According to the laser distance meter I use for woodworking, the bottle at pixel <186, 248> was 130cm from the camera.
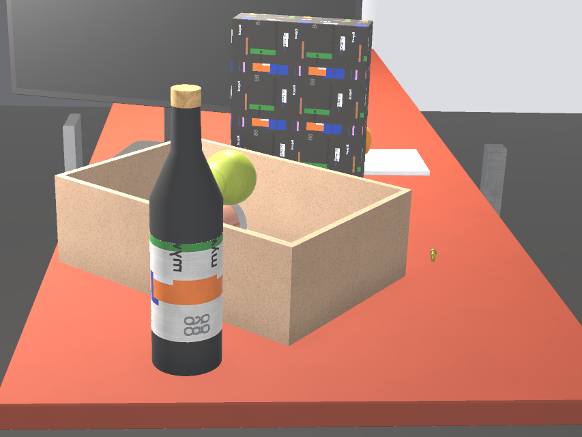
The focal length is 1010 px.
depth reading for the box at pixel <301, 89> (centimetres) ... 181.2
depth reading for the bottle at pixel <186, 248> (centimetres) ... 130
